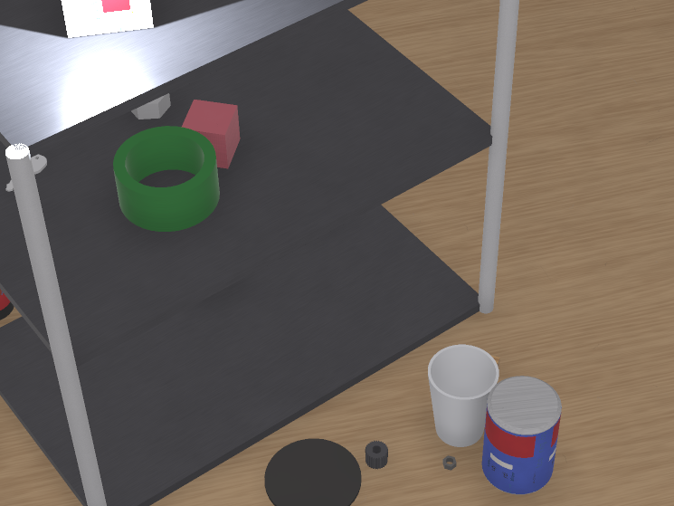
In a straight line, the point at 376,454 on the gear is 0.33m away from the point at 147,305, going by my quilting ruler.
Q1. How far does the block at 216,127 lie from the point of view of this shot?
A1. Approx. 1.53m.

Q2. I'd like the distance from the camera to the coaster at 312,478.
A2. Approx. 1.61m.

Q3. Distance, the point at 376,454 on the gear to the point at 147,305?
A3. 0.33m.

